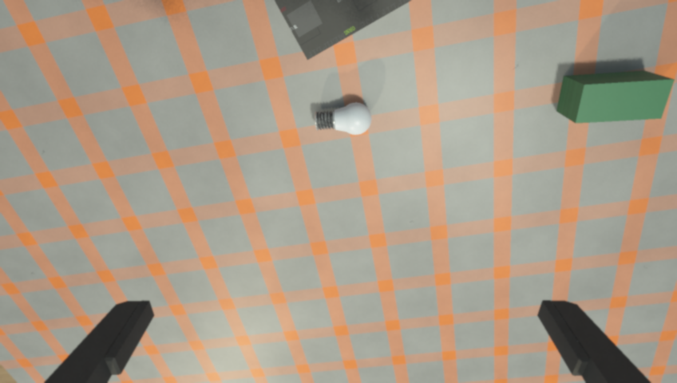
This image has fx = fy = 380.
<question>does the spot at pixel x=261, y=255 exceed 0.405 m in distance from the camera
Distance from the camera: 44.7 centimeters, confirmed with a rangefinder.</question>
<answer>Yes</answer>
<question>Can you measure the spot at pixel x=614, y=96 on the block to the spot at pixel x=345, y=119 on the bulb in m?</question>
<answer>~0.221 m</answer>
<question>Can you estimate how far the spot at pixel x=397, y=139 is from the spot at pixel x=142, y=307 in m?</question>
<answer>~0.288 m</answer>
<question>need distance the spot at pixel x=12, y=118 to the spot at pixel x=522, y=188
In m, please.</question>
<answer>~0.518 m</answer>
